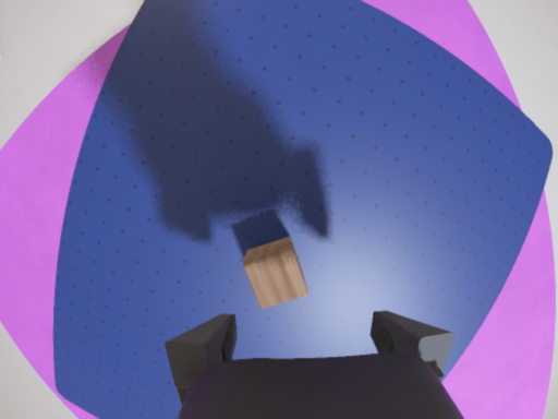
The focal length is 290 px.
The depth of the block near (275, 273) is 6.2 inches.
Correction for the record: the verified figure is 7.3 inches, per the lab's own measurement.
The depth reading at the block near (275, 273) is 7.3 inches.
